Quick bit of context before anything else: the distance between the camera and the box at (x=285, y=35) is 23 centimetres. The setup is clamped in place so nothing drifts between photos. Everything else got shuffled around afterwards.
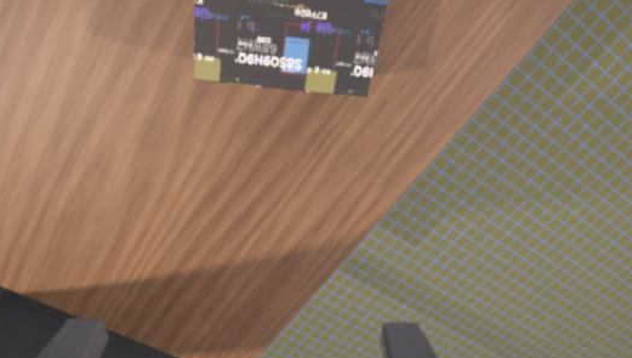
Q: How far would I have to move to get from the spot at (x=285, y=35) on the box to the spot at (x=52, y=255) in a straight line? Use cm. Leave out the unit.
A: 26
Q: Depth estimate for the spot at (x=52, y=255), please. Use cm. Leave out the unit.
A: 32.8
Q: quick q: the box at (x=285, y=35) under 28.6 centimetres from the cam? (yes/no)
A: Yes.
